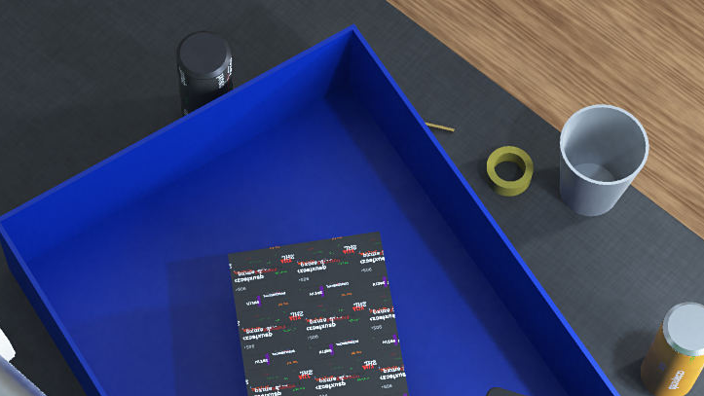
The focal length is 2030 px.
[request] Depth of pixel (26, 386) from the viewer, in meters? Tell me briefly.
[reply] About 1.64 m from the camera.
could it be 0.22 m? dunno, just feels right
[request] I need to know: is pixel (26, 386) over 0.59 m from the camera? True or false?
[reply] True
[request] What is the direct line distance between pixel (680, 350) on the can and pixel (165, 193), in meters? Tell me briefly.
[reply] Roughly 0.54 m.
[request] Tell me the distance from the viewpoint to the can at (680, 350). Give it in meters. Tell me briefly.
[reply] 1.85 m or so.
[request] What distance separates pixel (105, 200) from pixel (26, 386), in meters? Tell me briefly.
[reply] Around 0.38 m.
